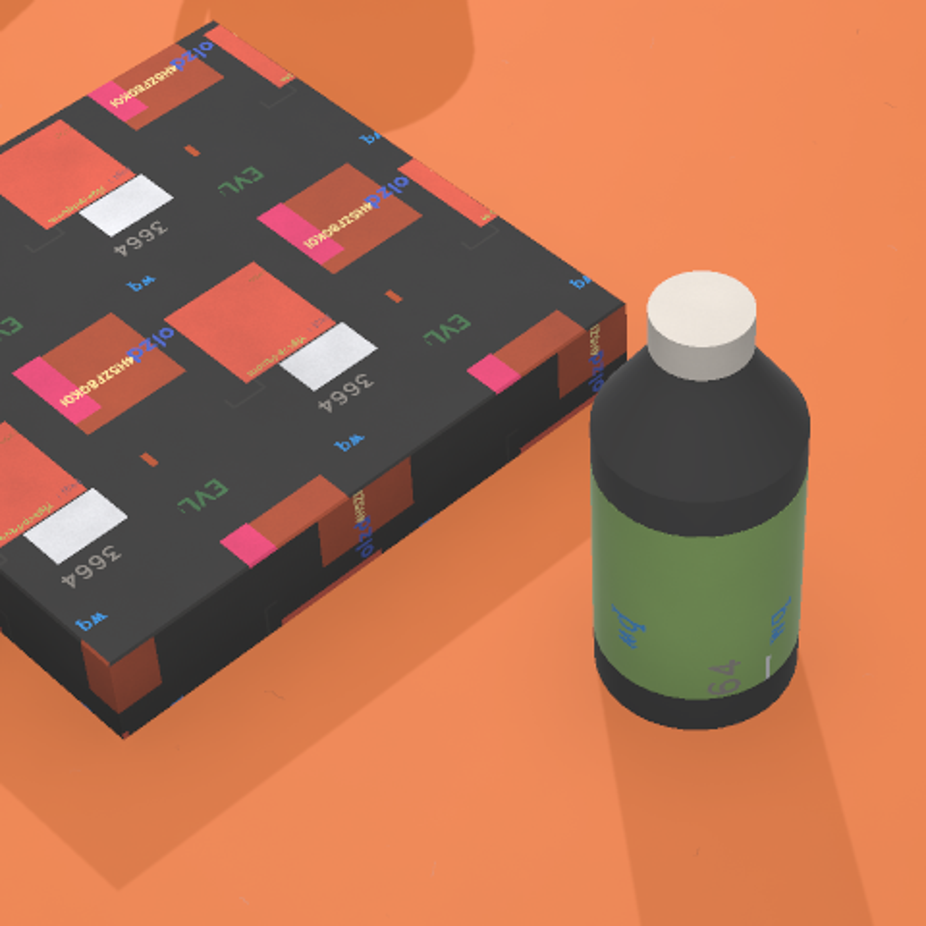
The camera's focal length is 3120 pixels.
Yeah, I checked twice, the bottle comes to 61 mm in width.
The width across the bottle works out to 61 mm.
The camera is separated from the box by 994 mm.
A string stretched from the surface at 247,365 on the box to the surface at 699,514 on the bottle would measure 195 mm.
